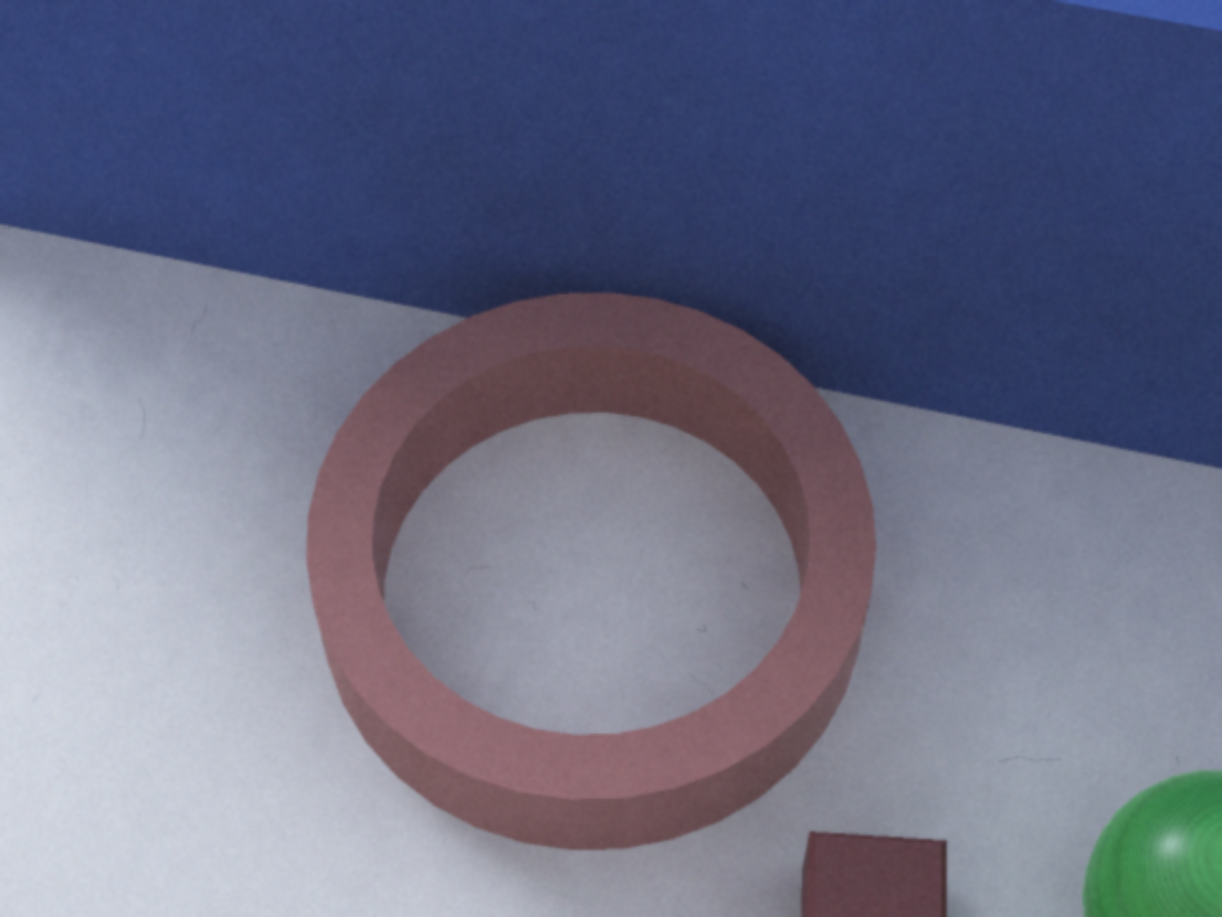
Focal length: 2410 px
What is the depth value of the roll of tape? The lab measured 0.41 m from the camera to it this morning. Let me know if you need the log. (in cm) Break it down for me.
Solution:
Distance = 41.0 cm (as stated)
Answer: 41.0 cm
